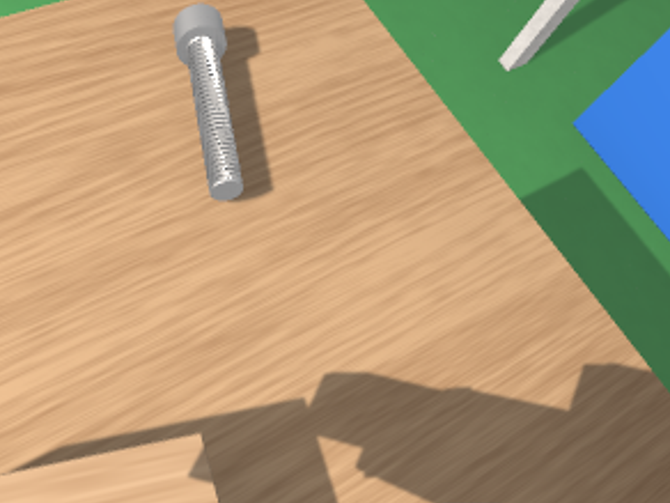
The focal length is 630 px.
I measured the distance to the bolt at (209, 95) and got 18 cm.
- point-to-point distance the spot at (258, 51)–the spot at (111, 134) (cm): 6
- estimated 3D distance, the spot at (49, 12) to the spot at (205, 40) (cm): 5
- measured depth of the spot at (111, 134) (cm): 18
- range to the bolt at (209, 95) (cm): 18
